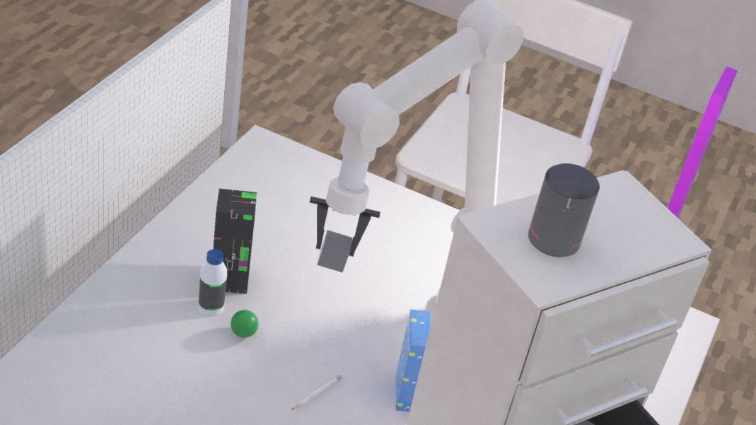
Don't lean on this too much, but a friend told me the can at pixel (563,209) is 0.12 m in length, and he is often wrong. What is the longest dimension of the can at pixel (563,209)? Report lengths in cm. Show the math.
Distance ≈ 163.5 cm
Endpoints: (548, 254), (577, 165)
Size in the image = √((577 − 548)² + (254 − 165)²) = 94 px
Focal length ≈ 1220 px
Real size = distance × size in the image ÷ focal length = 163.5 × 94 ÷ 1220 = 12.6 cm
